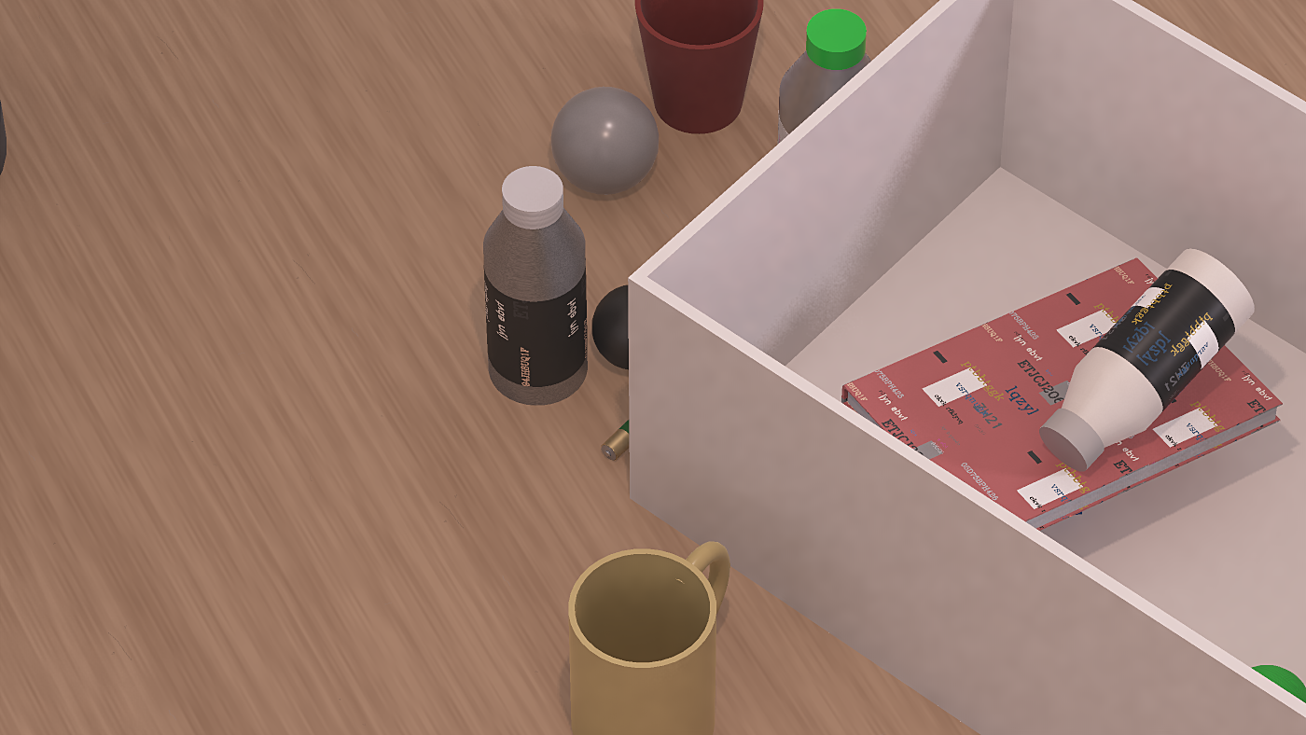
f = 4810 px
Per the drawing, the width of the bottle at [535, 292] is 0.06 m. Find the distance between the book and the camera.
2.88 m
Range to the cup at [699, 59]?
3.03 m
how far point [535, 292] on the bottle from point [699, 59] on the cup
0.24 m
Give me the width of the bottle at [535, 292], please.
0.06 m
